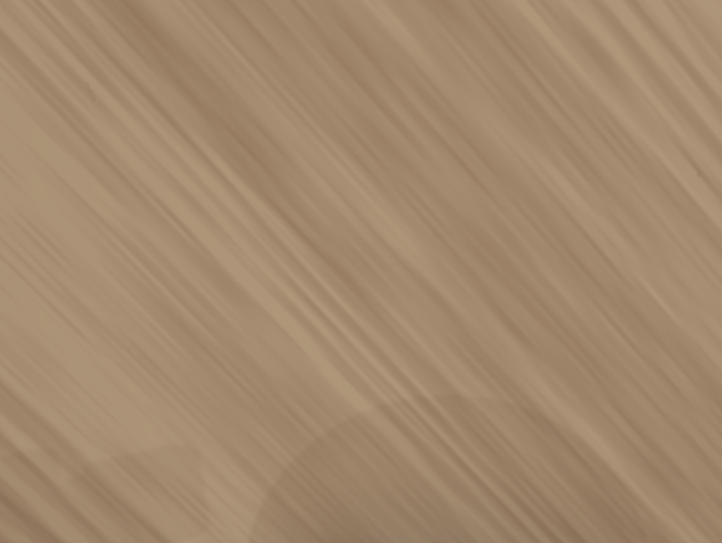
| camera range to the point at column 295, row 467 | 23 centimetres |
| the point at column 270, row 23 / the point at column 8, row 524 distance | 15 centimetres |
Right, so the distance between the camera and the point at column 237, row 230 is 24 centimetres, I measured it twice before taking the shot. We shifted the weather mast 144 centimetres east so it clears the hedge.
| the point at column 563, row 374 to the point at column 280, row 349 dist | 8 centimetres |
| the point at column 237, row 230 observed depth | 24 centimetres |
